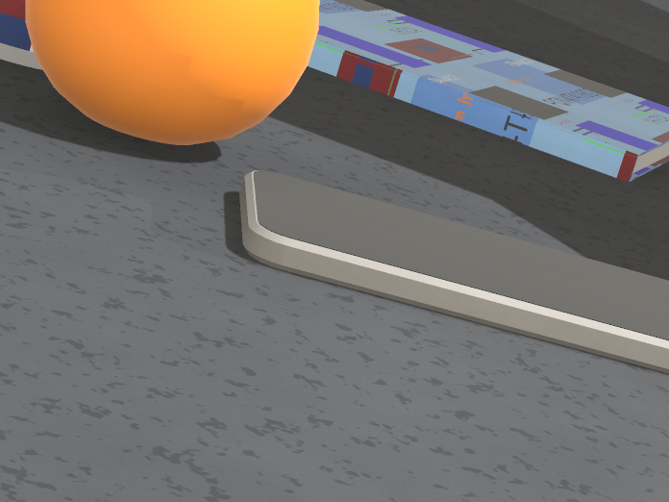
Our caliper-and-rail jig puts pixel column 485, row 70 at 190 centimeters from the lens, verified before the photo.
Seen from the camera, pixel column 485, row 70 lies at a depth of 190 centimeters.
